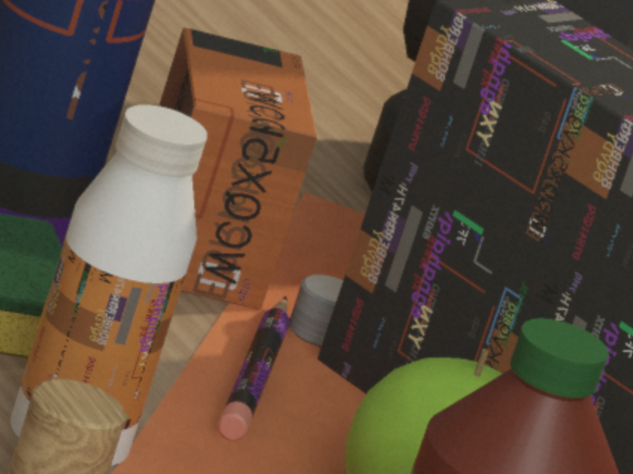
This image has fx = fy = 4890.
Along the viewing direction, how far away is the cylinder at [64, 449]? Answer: ~1.7m.
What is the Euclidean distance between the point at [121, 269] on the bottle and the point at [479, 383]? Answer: ~0.14m.
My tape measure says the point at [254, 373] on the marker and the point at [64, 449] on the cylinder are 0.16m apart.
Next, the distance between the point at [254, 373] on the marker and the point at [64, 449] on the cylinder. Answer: 0.16m.
